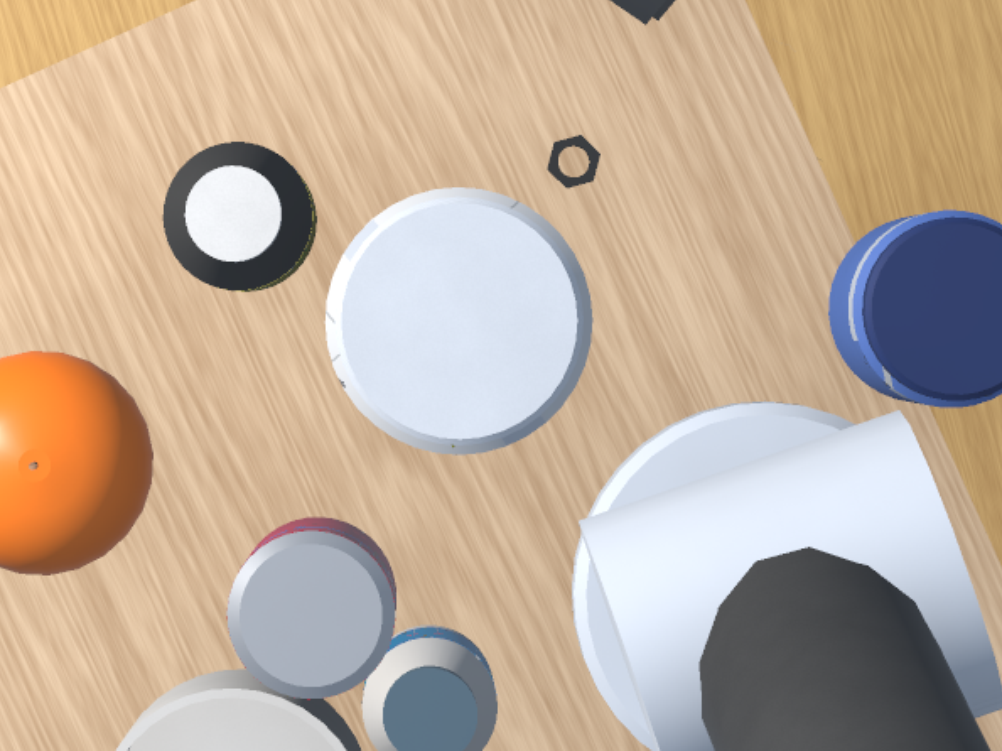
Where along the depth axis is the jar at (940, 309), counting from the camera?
The depth is 187 cm.
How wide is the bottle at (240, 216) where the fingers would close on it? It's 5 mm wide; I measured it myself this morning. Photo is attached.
It looks closer to 5 cm, so I'd double-check that 5 mm.
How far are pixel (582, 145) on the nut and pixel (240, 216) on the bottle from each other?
Straight line: 18 cm.
